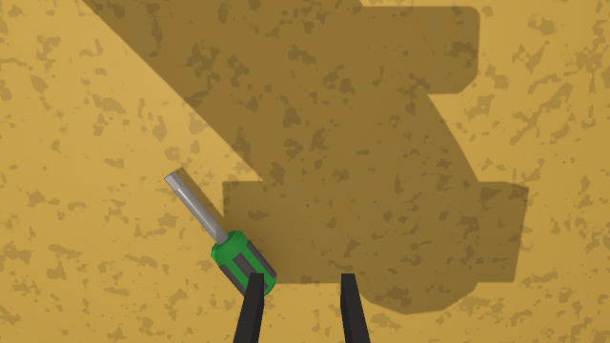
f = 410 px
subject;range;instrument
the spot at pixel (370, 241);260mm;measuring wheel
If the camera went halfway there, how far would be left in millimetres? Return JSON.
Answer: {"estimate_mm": 130}
